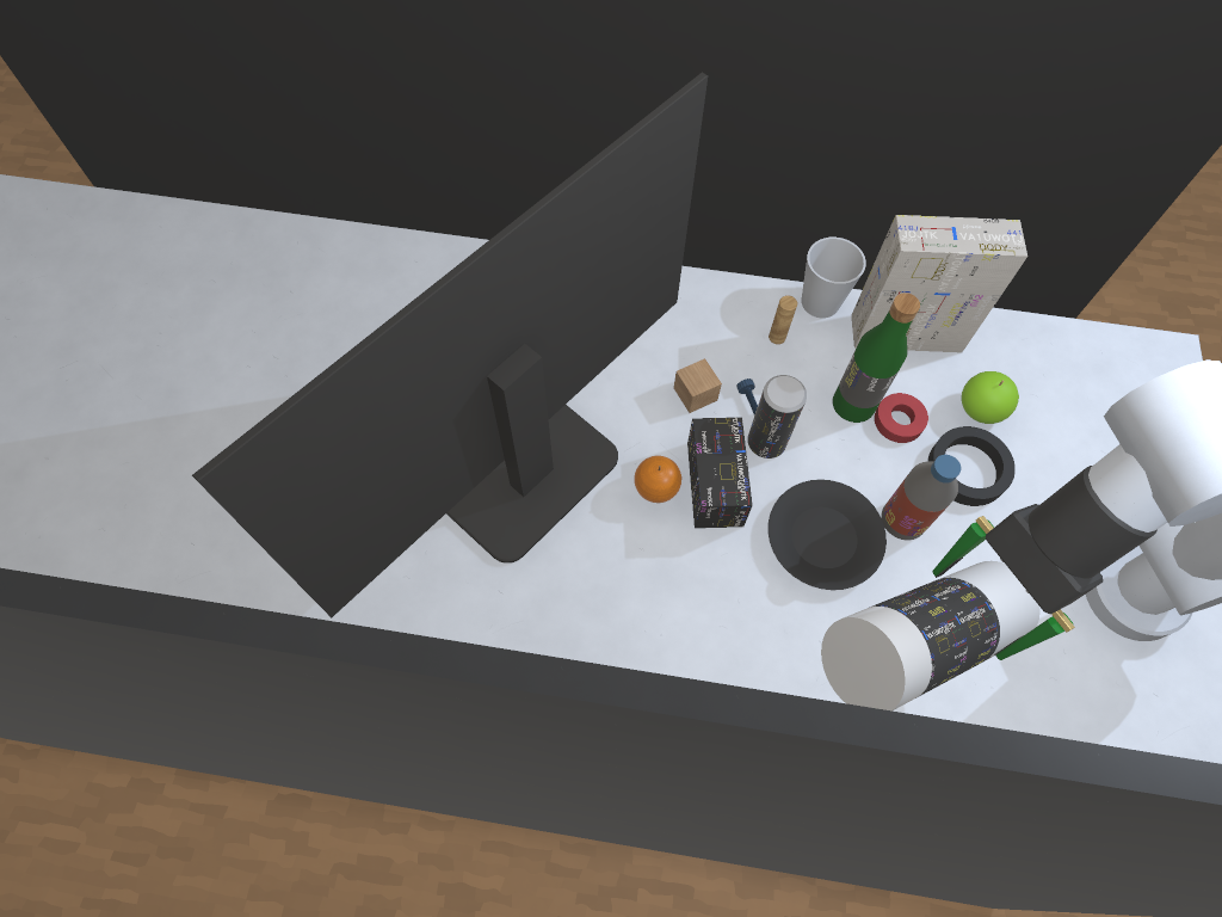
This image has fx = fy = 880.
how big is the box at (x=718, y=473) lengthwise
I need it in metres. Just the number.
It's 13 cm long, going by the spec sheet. 0.13
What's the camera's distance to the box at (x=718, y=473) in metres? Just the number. 1.024
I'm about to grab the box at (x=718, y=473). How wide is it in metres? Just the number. 0.067
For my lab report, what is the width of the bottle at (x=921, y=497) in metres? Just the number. 0.054
